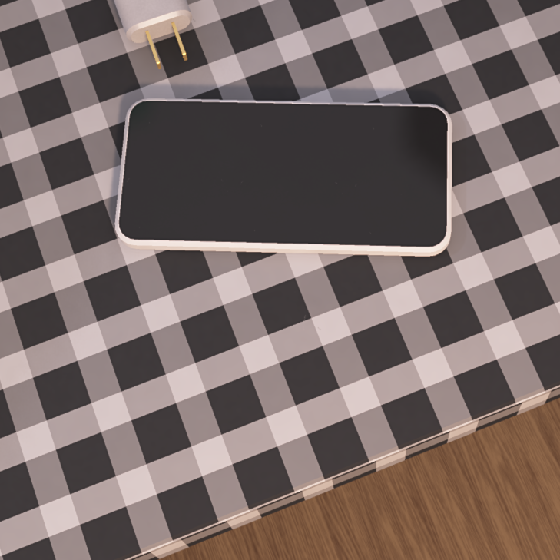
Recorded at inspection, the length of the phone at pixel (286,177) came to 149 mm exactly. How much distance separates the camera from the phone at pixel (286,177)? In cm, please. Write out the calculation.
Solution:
Real span = 14.9 cm (as stated)
Opposite edges: (120, 172), (451, 180)
Span in pixels = √((451 − 120)² + (180 − 172)²) = 331 px
Focal length ≈ 1310 px
Depth = focal length × real span ÷ span in pixels = 1310 × 14.9 ÷ 331 = 59.0 cm
